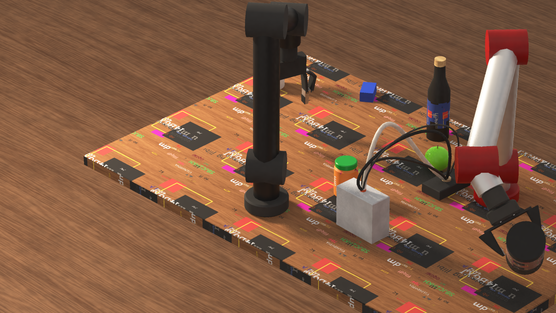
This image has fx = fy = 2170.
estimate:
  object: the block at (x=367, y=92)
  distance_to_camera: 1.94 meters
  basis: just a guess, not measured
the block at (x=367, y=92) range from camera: 5.9 meters
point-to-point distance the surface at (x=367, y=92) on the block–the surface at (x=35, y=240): 1.45 meters
